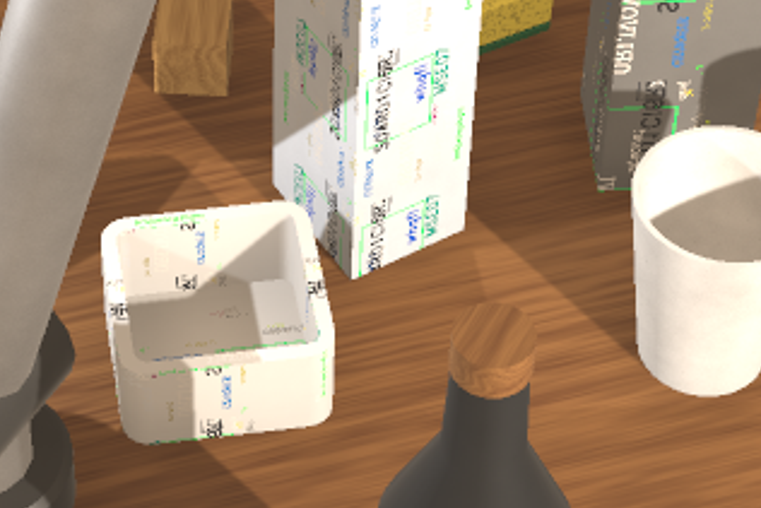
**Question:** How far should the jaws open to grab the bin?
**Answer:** approx. 0.1 meters

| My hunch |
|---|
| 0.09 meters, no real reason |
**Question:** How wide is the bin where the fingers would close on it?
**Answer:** approx. 0.1 meters

